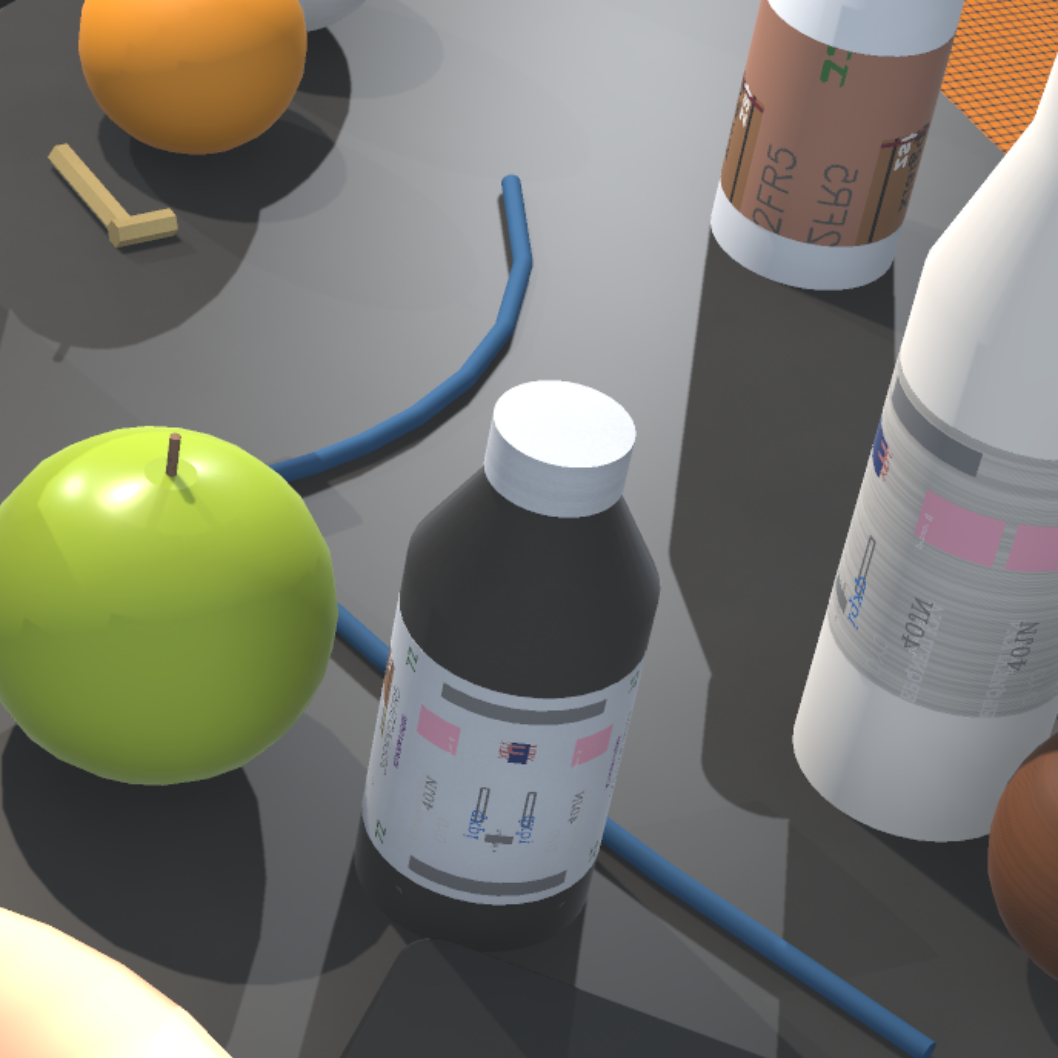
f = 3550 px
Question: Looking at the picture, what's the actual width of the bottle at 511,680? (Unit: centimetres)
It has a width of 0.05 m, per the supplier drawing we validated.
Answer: 5 centimeters.

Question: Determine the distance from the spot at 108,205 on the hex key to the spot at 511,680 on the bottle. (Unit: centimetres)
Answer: Roughly 27.8 centimeters.

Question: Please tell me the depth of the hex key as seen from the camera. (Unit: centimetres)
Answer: Roughly 92 centimeters.

